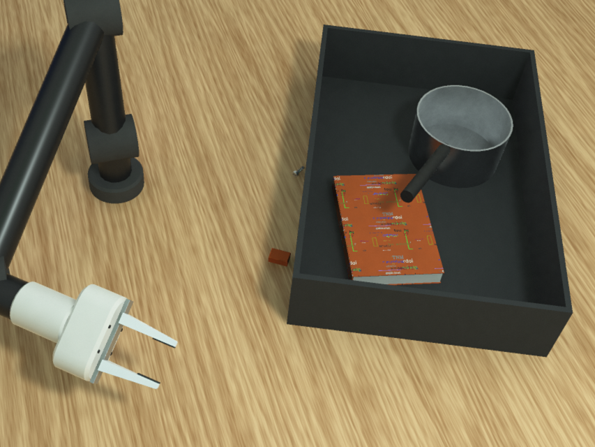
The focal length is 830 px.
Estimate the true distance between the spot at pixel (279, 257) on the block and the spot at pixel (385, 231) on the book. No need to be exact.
about 0.18 metres
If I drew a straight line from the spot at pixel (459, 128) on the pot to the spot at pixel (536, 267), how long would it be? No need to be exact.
about 0.35 metres
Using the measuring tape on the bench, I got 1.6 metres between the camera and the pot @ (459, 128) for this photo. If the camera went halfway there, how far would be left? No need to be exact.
0.8 metres
